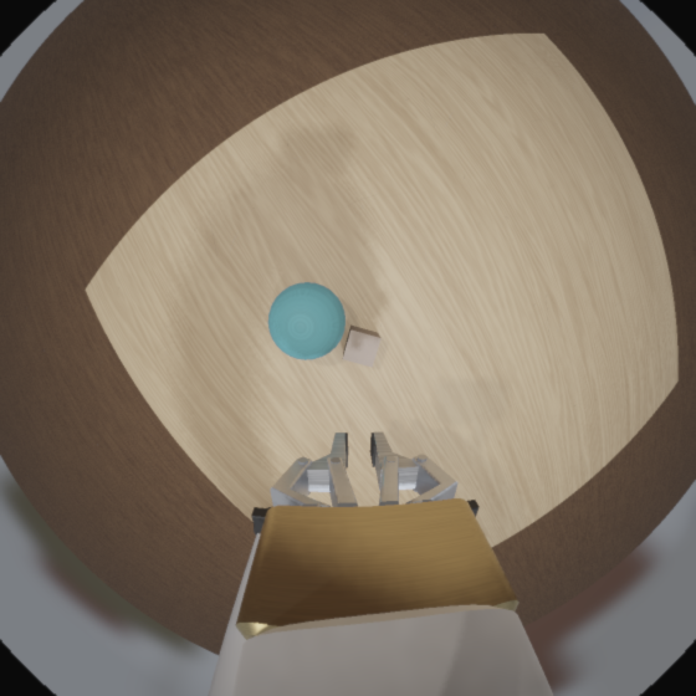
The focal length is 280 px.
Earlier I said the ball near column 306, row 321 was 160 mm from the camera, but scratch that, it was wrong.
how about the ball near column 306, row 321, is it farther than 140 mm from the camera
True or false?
True.

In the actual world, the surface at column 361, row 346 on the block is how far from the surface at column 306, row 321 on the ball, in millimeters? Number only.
63

